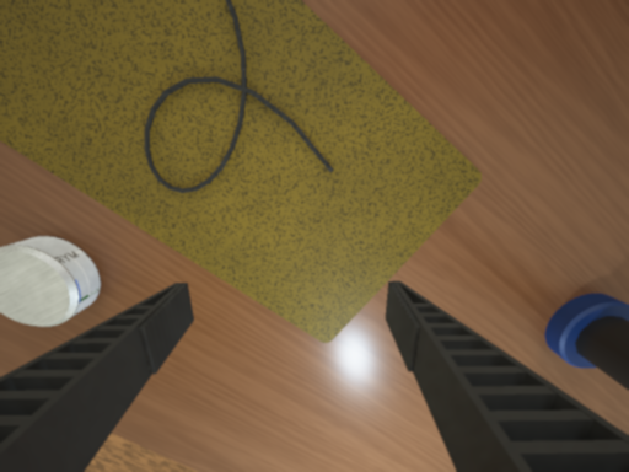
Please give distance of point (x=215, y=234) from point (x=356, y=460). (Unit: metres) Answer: roughly 0.379 metres
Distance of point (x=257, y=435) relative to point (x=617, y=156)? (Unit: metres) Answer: roughly 0.518 metres
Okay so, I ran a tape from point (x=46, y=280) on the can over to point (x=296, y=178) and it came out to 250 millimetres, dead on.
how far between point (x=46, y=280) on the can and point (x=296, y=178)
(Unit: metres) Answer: 0.25 metres
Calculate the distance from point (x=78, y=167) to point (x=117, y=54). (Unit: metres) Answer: roughly 0.107 metres
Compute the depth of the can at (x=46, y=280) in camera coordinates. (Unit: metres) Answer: roughly 0.232 metres
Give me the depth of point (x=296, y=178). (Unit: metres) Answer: roughly 0.244 metres
